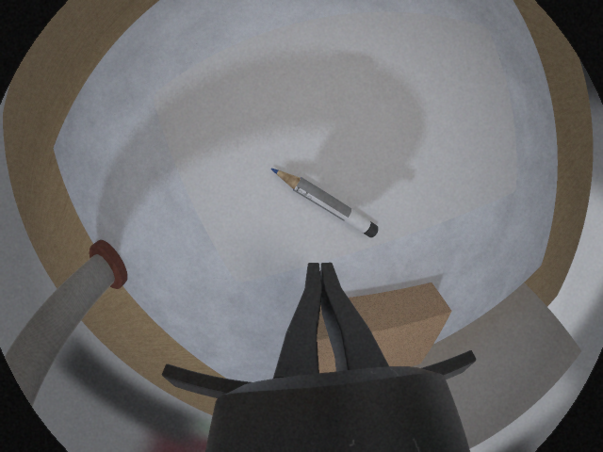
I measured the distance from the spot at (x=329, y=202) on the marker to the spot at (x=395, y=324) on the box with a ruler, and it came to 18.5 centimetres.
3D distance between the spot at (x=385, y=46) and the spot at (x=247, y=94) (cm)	16.8
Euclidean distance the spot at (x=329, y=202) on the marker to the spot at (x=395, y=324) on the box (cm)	18.5
